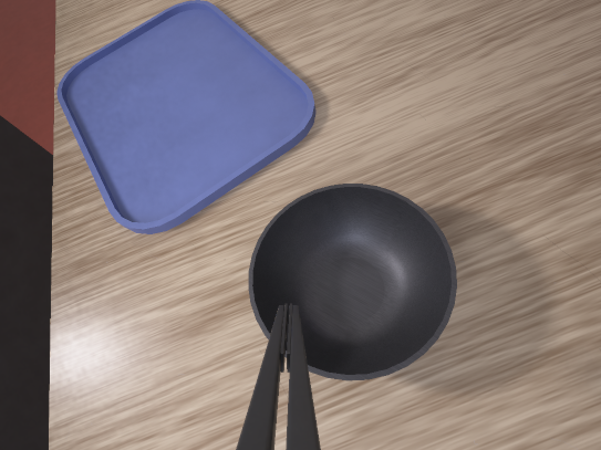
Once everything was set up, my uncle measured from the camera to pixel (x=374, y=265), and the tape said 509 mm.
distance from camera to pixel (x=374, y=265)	509 mm
